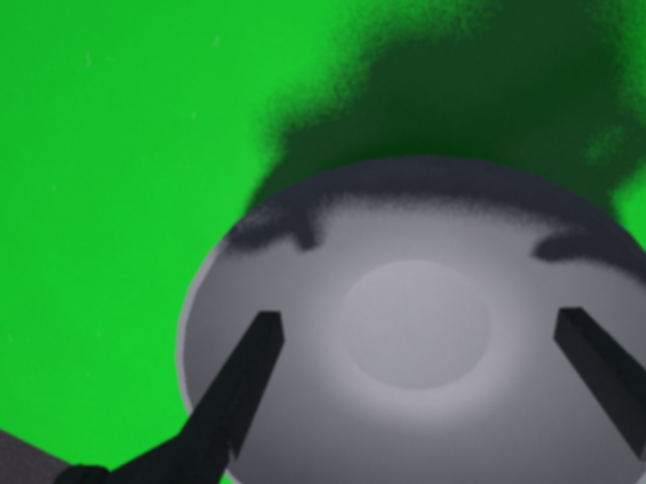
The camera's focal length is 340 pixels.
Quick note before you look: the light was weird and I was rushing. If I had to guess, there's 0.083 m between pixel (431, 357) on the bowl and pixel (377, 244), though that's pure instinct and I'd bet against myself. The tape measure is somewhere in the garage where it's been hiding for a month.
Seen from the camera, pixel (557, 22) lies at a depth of 0.12 m.
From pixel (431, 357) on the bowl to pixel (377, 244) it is 0.072 m.
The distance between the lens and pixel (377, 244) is 0.164 m.
